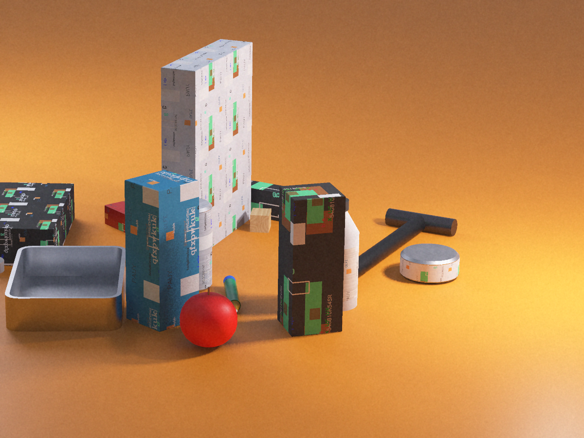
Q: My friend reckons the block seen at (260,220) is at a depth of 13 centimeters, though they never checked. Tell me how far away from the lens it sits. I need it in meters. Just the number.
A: 2.66
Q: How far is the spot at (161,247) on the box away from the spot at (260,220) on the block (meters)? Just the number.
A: 0.44
